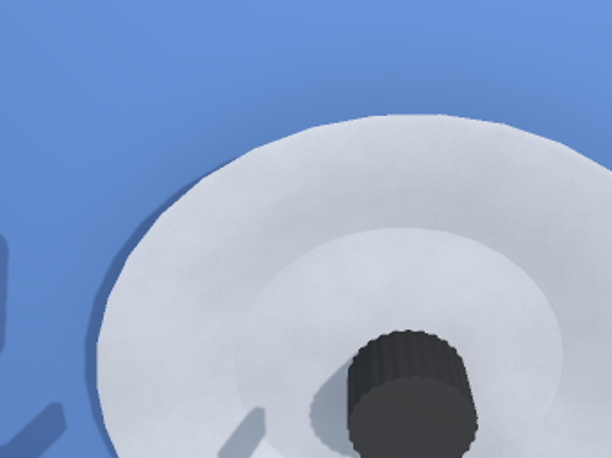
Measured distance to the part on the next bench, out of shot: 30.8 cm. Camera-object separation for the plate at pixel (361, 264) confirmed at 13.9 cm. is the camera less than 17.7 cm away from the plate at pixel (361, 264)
Yes.

